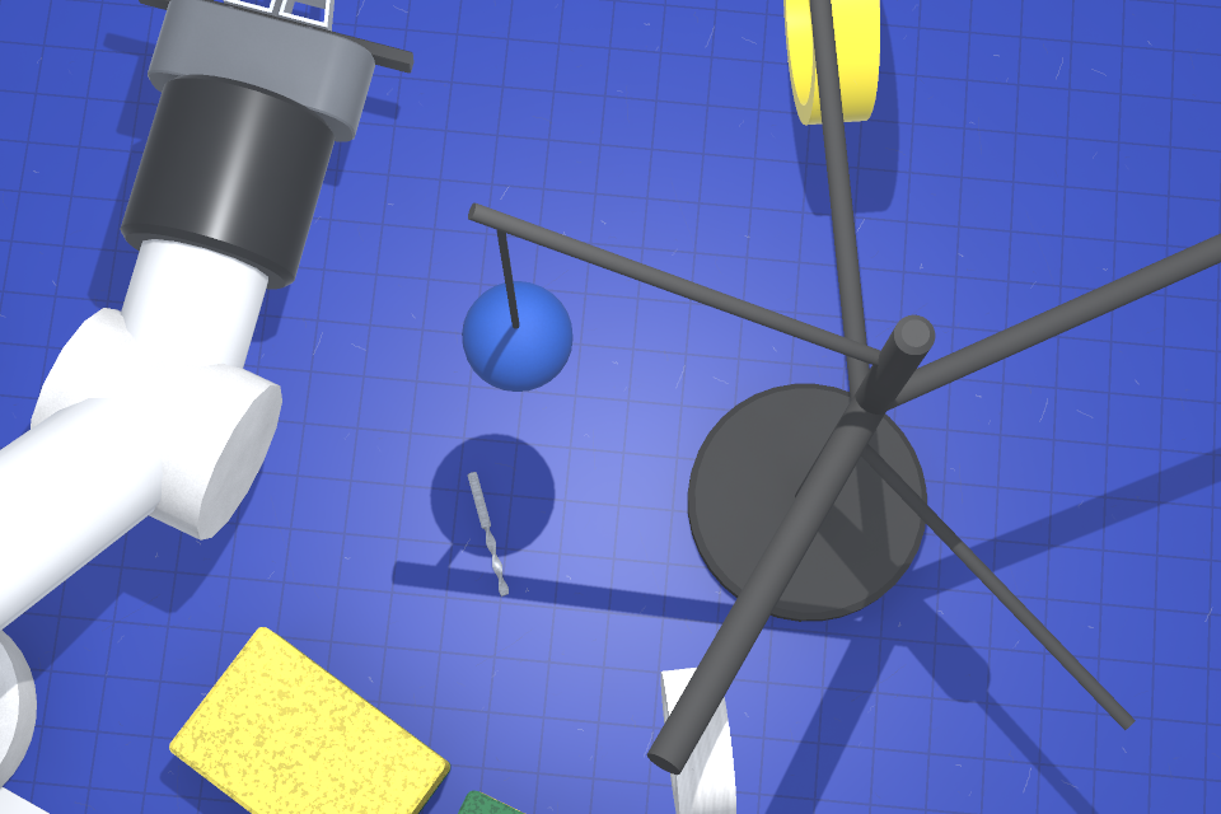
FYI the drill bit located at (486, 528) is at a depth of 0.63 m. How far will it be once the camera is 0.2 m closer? 0.43 m
